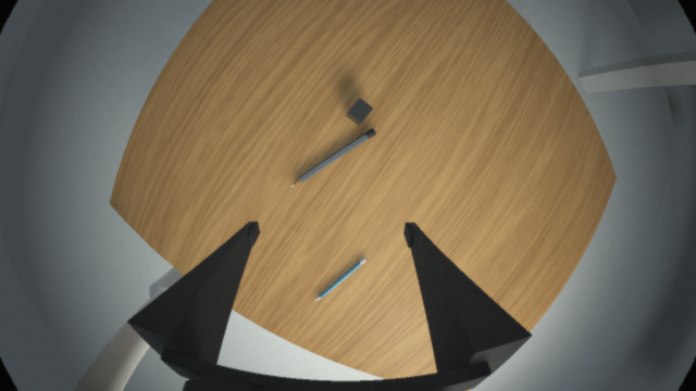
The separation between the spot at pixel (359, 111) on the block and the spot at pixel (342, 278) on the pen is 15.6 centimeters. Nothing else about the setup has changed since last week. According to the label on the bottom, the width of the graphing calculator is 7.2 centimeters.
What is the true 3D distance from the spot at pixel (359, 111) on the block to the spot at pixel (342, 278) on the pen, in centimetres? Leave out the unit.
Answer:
15.6
